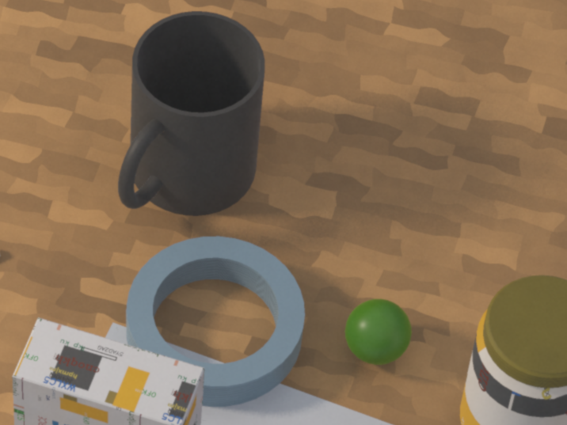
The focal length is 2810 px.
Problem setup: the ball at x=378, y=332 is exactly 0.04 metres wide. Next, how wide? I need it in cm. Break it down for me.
Actual size ≈ 4.0 cm, as given
No estimate is needed, so the answer is 4.0 cm.
